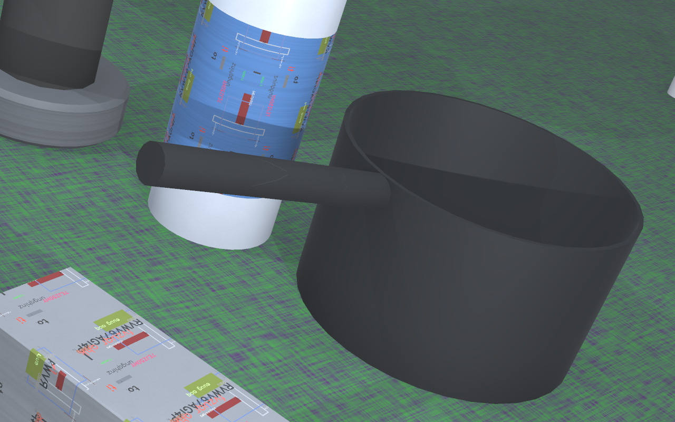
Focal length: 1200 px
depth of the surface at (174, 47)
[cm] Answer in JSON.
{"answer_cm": 107.8}
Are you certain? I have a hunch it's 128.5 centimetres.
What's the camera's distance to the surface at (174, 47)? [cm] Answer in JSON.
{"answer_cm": 107.8}
